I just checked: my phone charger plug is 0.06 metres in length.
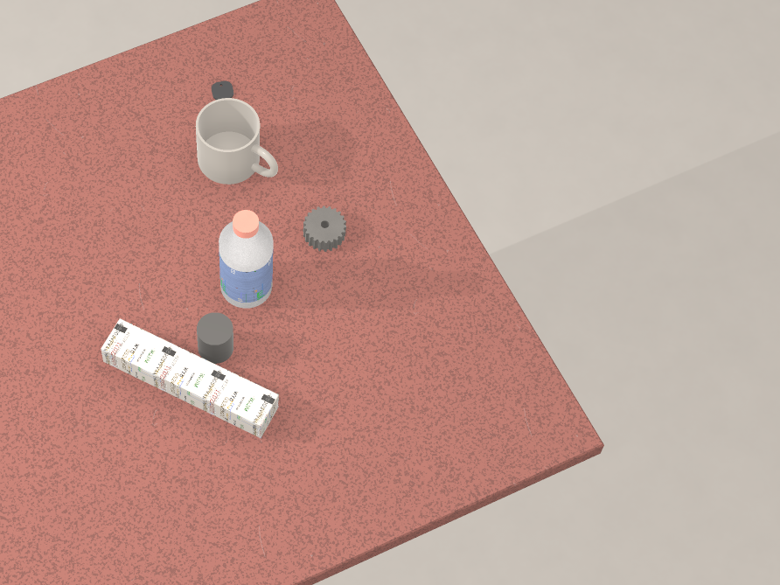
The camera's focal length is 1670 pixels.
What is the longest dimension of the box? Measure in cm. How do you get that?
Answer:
Depth ≈ 193.5 cm
Edge pixels: (108, 337), (272, 417)
Span in the image = √((272 − 108)² + (417 − 337)²) = 182 px
Actual span = depth × span in the image ÷ focal length = 193.5 × 182 ÷ 1670 = 21.1 cm
